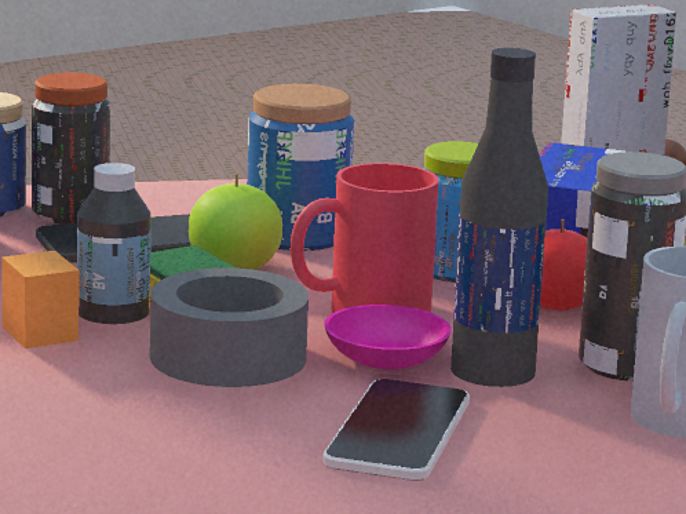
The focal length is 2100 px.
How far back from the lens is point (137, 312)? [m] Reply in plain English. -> The range from the camera to point (137, 312) is 1.55 meters.
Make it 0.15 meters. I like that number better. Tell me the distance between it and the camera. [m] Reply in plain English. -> Measured from the camera, point (137, 312) is 1.55 meters away.
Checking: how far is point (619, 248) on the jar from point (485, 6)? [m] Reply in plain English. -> A straight line from point (619, 248) on the jar to point (485, 6) would be 5.07 meters long.
